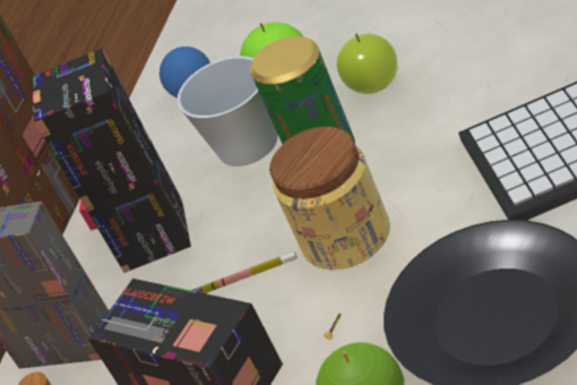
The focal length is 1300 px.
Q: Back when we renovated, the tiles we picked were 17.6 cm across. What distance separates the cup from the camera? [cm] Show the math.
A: Actual size ~ 7.0 cm
Edges: (193, 125), (263, 102)
Apparent size = sqrt((263 - 193)**2 + (125 - 102)**2) = 74 px
Depth = focal length * actual size / apparent size = 1300 * 7.0 / 74 = 123.0 cm
